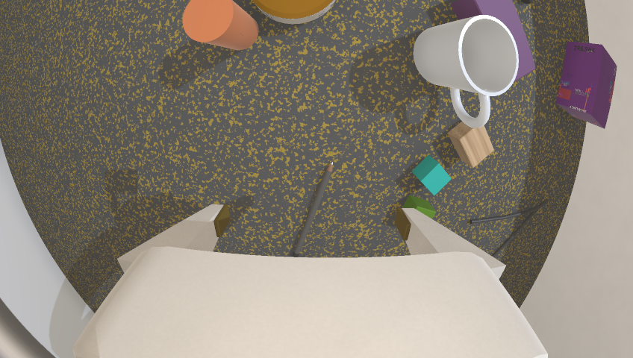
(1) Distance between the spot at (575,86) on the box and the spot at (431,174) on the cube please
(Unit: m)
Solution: Somewhere around 0.276 m.
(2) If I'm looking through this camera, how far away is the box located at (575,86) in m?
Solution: Roughly 0.197 m from the viewpoint.
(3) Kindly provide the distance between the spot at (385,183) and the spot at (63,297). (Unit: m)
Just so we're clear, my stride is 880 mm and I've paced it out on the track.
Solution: My estimate is 0.789 m.
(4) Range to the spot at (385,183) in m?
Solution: 0.287 m from the camera.
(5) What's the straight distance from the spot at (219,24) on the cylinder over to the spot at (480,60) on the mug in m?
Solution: Looks like 0.237 m.
